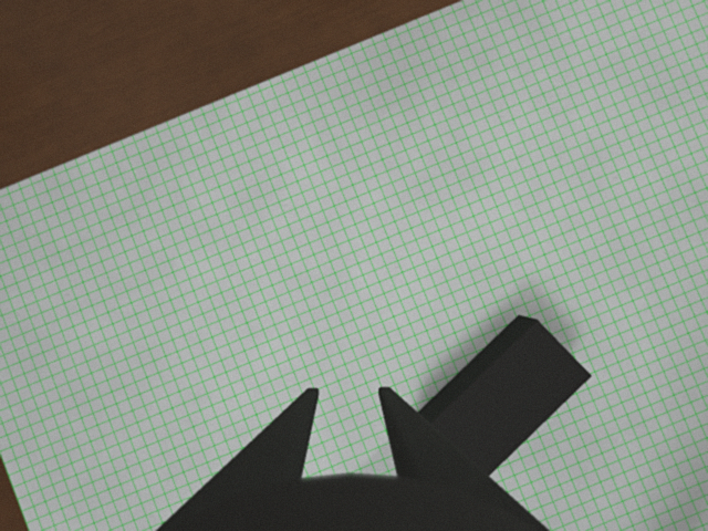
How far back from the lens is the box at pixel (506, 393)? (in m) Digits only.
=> 0.265
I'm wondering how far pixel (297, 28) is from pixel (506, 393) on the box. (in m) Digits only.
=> 1.112
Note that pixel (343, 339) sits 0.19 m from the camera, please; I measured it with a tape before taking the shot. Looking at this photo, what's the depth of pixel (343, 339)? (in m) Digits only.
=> 0.19
